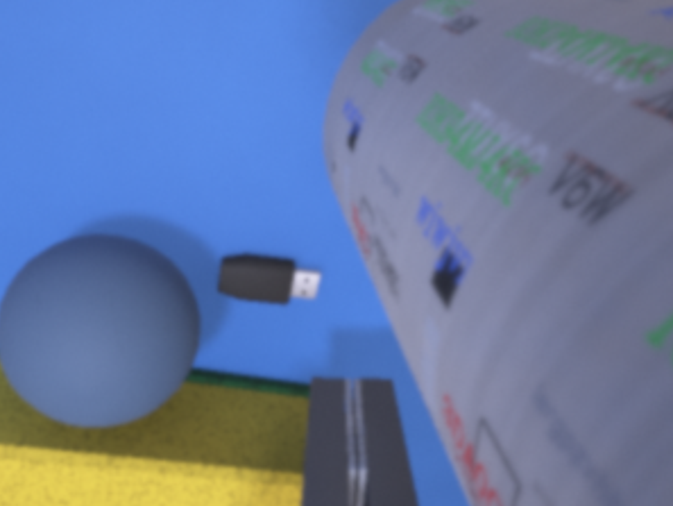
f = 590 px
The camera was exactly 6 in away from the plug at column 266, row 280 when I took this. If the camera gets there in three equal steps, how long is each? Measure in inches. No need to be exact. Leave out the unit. 2
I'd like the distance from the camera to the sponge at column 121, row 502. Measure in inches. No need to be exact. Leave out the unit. 5
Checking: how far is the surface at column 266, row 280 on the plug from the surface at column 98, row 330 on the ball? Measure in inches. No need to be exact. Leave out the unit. 2
